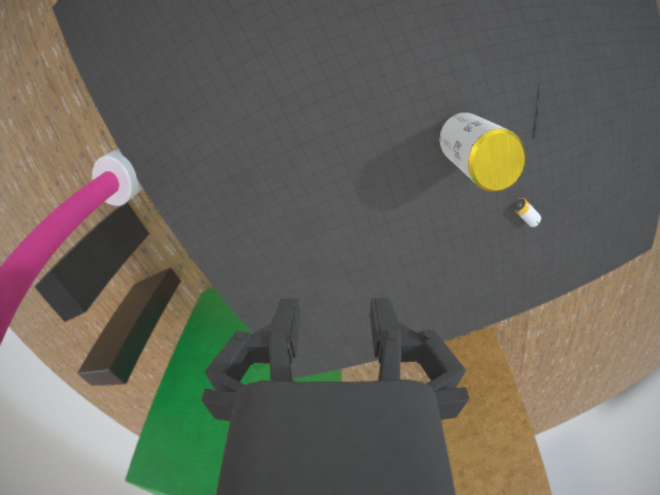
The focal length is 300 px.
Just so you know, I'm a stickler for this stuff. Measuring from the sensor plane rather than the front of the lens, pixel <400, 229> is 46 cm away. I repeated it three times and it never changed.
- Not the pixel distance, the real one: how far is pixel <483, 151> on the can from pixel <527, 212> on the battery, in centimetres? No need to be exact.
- 20 cm
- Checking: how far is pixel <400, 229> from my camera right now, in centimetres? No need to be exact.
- 46 cm
